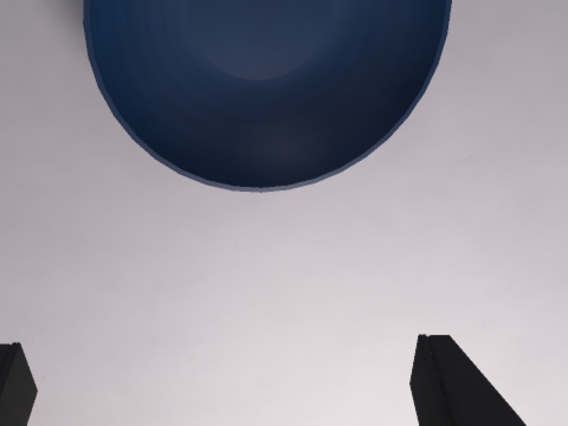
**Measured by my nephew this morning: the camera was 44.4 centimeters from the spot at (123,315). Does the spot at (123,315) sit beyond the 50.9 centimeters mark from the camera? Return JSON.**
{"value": false}

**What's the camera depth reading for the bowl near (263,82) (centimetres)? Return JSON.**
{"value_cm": 37.5}

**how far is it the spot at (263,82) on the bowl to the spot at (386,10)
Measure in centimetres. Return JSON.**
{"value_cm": 7.8}

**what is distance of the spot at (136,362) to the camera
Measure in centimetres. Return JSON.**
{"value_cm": 46.8}

